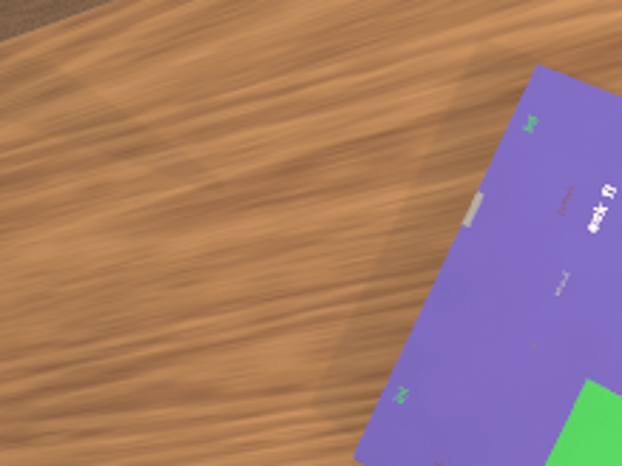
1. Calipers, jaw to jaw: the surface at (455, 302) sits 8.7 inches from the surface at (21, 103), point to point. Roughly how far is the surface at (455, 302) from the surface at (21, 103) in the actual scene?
8.7 inches
